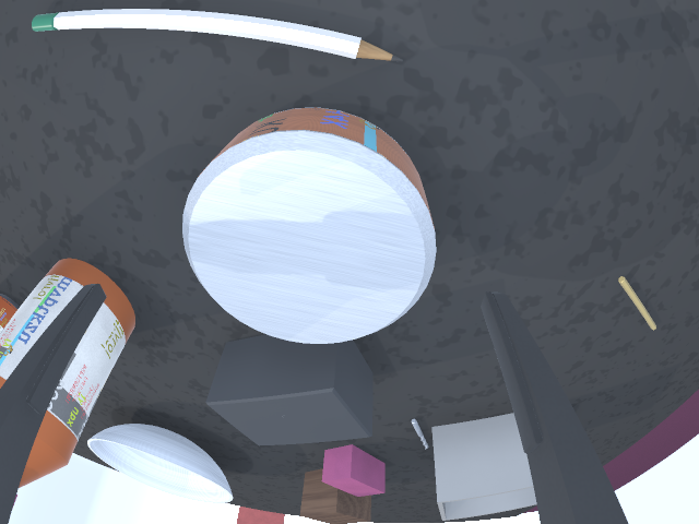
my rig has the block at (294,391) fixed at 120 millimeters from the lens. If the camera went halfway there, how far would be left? That comes to 60 millimeters.
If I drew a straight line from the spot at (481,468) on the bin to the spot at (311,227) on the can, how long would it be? I get 169 millimeters.
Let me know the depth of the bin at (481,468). It's 168 millimeters away.
